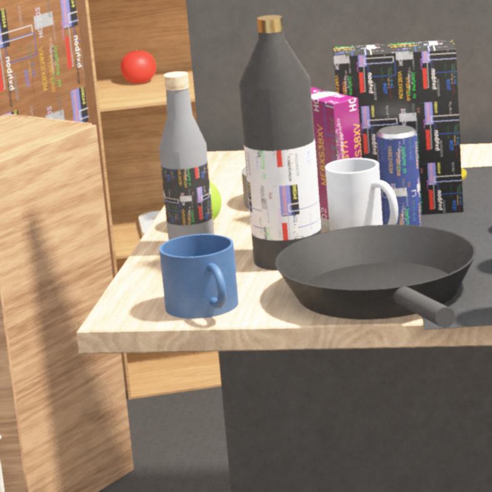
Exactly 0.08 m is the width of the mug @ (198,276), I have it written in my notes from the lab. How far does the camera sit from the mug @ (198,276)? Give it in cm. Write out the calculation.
Physical span ≈ 8.0 cm (given)
Opposite edges: (162, 279), (235, 273)
Apparent span = √((235 − 162)² + (279 − 273)²) = 73 px
Focal length ≈ 1880 px
Depth = focal length × physical span ÷ apparent span = 1880 × 8.0 ÷ 73 = 206.0 cm
